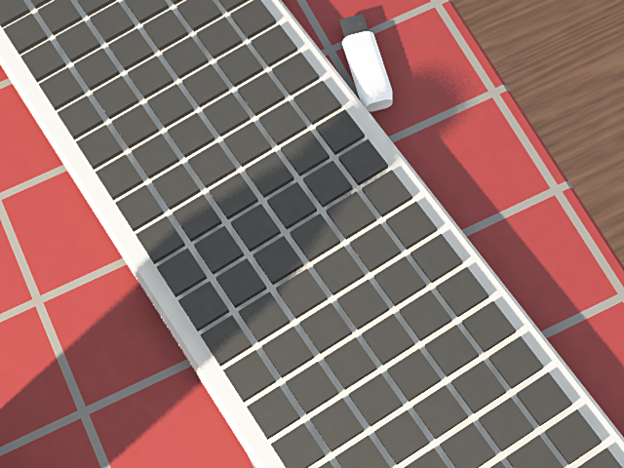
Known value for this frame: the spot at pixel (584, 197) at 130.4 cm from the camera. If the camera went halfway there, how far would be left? 65.2 cm.
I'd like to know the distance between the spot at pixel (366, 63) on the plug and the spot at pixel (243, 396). 17.3 cm.
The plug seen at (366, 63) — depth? 58.9 cm.
